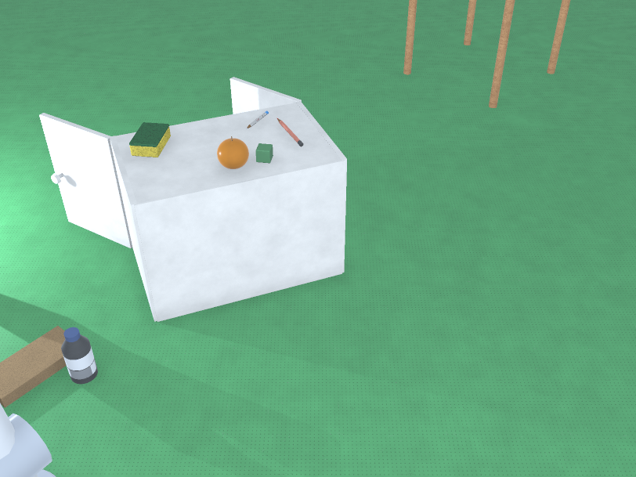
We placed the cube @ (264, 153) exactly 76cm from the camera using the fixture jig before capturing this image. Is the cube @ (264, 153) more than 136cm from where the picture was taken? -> no
